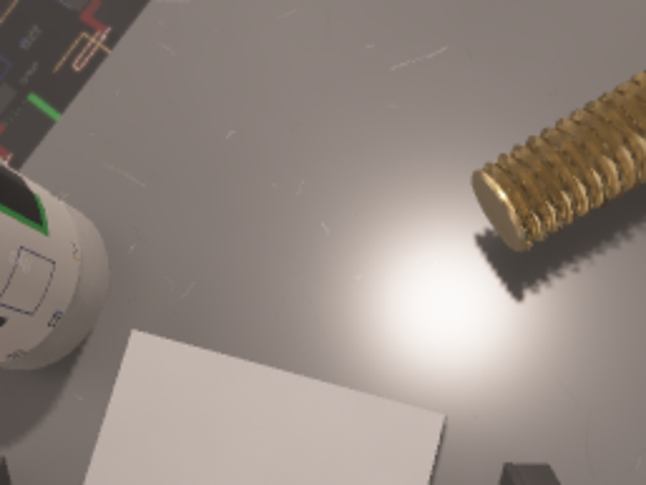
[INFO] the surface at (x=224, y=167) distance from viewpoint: 0.181 m
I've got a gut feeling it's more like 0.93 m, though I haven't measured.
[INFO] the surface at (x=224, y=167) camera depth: 0.181 m
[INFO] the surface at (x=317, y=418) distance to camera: 0.146 m
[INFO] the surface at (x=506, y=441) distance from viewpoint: 0.144 m
